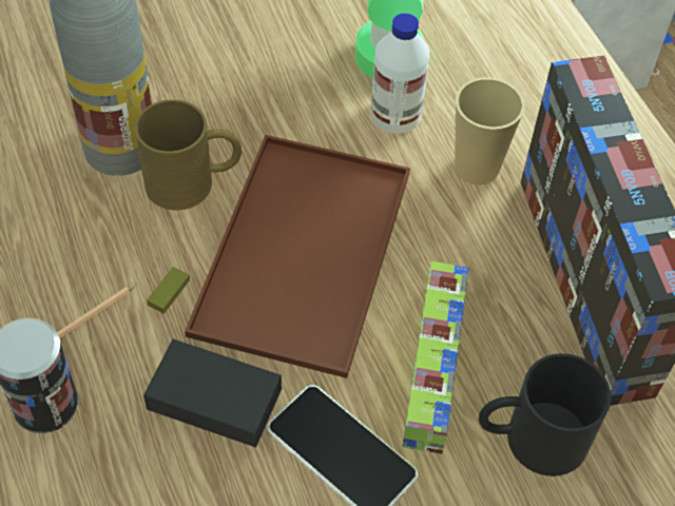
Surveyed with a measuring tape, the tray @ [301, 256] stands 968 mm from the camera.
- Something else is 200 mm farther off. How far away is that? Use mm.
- 1168 mm
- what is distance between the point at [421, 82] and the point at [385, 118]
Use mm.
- 51 mm
